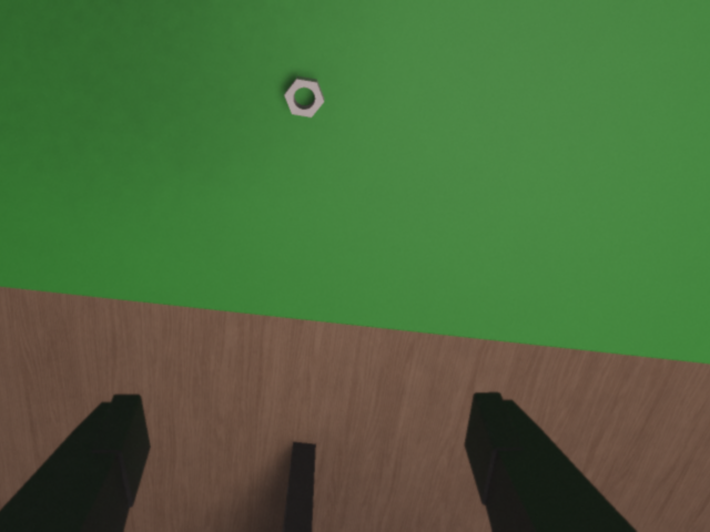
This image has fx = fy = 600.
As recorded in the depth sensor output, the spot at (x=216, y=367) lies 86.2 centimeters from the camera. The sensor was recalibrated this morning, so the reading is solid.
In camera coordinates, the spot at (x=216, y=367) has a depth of 86.2 centimeters.
